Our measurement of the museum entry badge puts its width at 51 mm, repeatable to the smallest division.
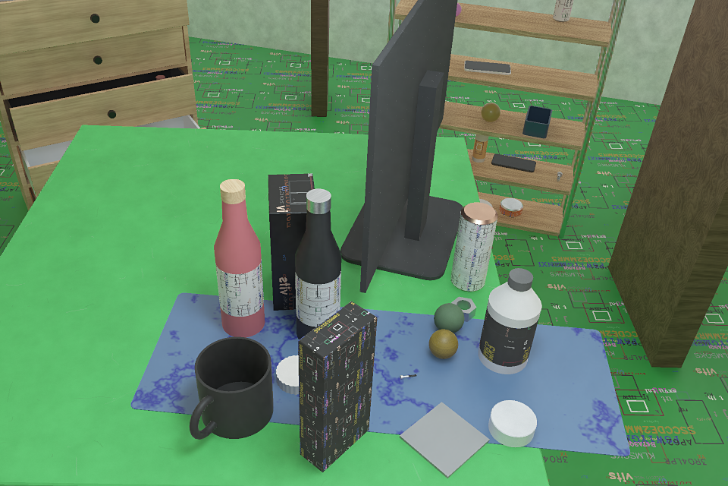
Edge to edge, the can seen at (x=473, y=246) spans 51 mm.
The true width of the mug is 85 mm.
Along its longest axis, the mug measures 120 mm.
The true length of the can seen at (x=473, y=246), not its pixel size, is 139 mm.
